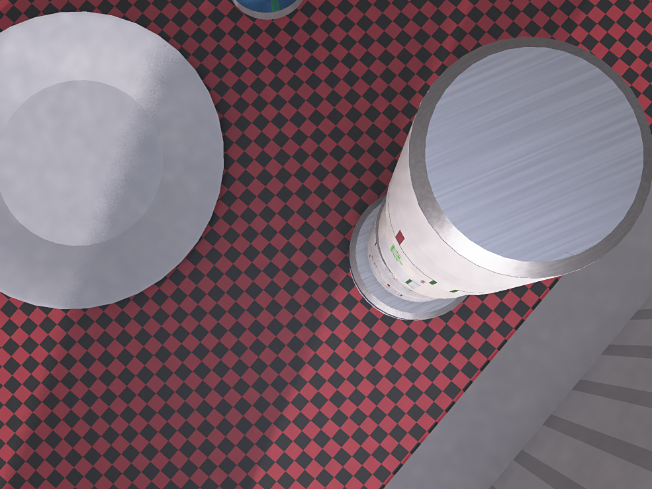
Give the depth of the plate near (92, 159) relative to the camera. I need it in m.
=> Approx. 0.666 meters
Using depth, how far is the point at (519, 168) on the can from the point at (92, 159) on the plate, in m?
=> Approx. 0.455 meters
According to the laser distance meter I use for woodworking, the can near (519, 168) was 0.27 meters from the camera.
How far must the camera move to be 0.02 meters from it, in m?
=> 0.25 meters
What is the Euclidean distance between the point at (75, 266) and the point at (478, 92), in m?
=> Approx. 0.455 meters
